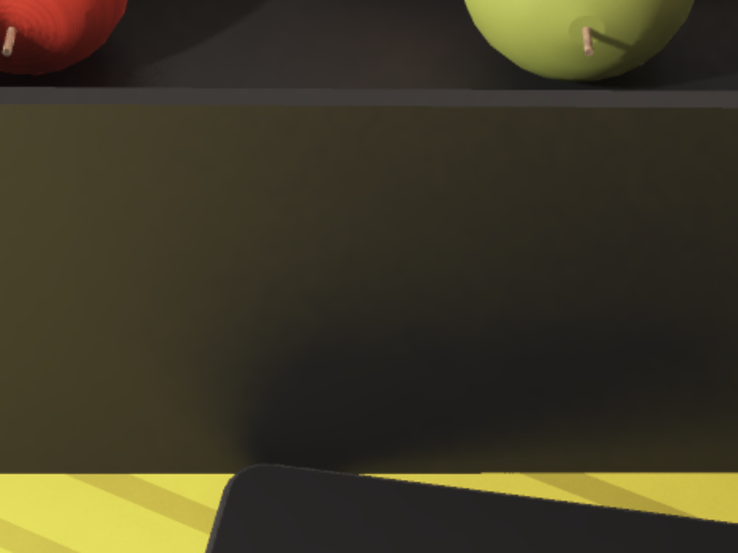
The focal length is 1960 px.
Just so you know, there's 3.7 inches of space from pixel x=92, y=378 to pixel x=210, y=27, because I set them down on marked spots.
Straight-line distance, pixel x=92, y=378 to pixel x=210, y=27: 3.7 inches.
